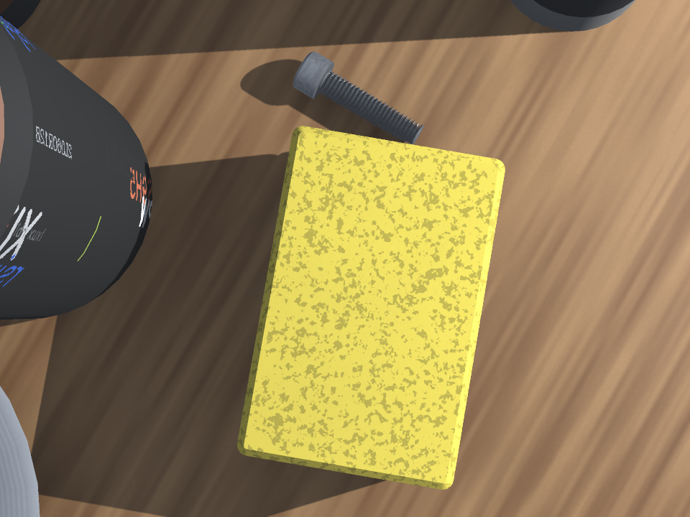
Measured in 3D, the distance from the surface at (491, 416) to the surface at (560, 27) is 119 mm.
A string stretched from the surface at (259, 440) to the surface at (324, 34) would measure 125 mm.
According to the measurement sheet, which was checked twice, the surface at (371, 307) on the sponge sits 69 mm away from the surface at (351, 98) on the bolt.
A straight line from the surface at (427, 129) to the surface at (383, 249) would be 58 mm long.
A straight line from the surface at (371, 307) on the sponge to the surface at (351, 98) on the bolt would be 69 mm long.
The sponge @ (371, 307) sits 255 mm from the camera.
